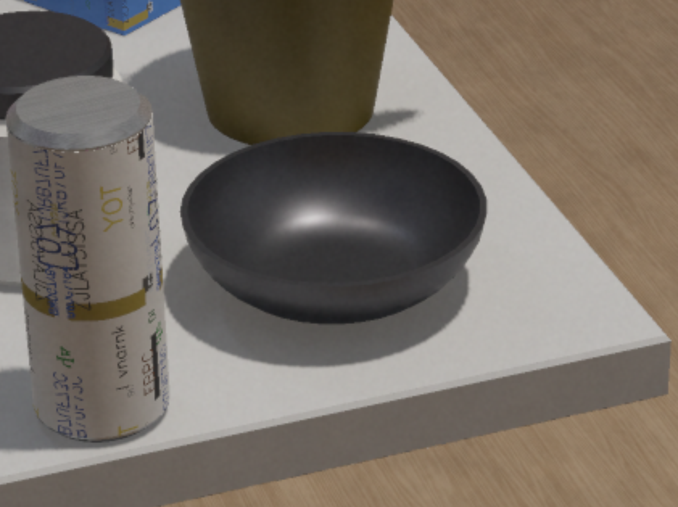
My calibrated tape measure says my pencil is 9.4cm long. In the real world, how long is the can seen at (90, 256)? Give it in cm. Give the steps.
Distance ≈ 91.0 cm
Edge pixels: (76, 76), (102, 442)
Apparent span = √((102 - 76)² + (442 - 76)²) = 367 px
Focal length ≈ 2440 px
Actual span = distance · apparent span / focal length = 91.0 · 367 / 2440 = 13.7 cm
